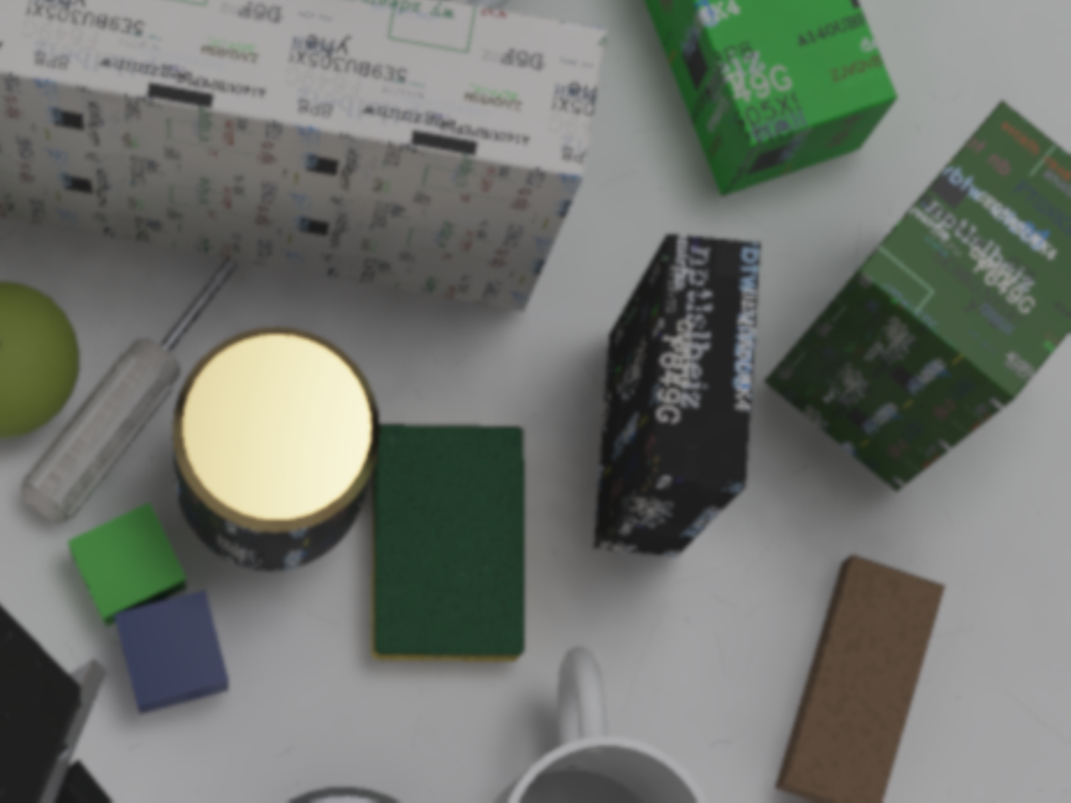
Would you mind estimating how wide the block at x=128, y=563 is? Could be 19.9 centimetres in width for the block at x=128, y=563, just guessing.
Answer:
3.5 centimetres
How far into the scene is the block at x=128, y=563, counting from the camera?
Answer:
124 centimetres
